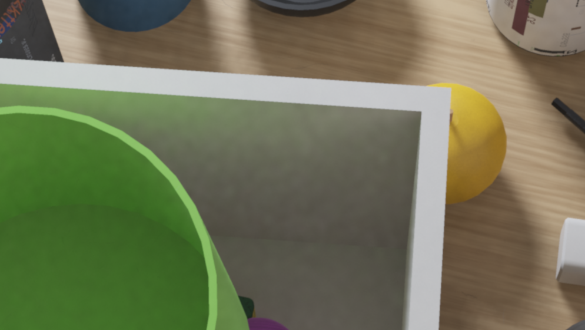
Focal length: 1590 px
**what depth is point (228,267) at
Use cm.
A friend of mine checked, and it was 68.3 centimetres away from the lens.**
68.3 centimeters from the camera.

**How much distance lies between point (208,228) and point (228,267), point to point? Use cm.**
1.9 centimeters

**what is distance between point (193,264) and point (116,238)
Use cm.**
I get 3.1 centimeters.

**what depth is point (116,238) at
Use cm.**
It's 58 centimeters away.

